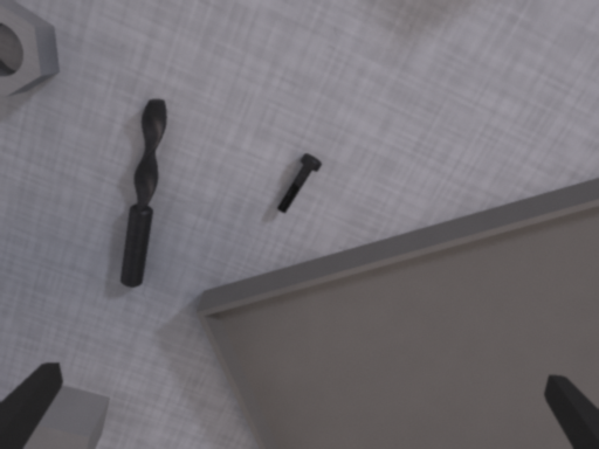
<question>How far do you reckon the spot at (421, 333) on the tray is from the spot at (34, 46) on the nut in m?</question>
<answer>0.22</answer>
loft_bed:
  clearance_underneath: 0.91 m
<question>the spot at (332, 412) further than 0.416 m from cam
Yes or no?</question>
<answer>No</answer>
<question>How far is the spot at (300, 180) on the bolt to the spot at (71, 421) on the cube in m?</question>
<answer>0.175</answer>
